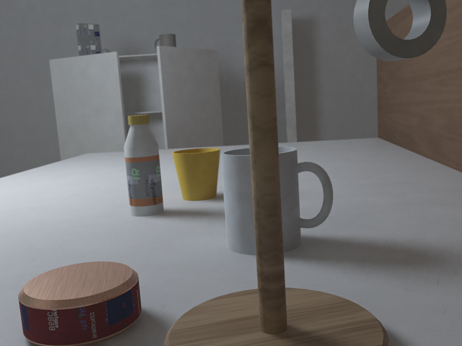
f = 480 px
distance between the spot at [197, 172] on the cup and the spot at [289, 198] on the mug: 302 mm
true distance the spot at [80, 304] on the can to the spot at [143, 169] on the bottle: 385 mm
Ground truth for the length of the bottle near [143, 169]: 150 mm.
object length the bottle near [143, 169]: 150 mm
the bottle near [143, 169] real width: 50 mm
